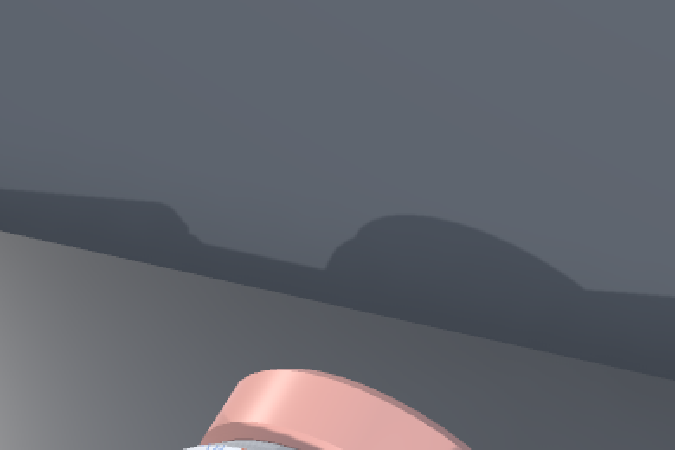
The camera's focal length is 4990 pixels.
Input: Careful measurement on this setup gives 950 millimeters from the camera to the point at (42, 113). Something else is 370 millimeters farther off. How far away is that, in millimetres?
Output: 1320
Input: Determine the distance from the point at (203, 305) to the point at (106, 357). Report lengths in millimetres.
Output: 21
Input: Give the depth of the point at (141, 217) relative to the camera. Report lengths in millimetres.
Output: 965
